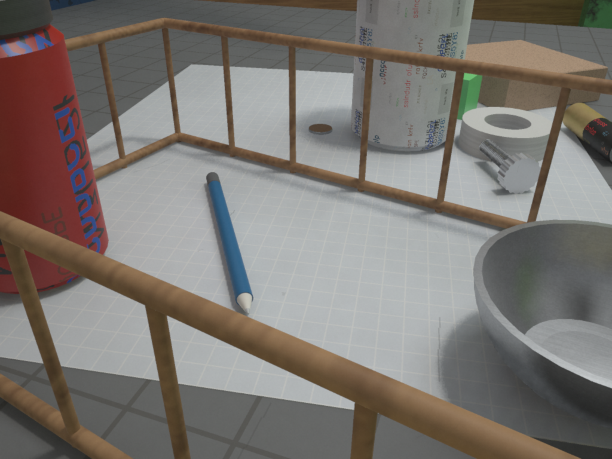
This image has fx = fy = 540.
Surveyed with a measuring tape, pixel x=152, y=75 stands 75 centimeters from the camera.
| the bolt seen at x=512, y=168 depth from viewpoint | 44 centimeters |
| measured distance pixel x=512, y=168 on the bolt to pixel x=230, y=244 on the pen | 24 centimeters |
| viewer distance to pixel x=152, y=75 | 75 centimeters |
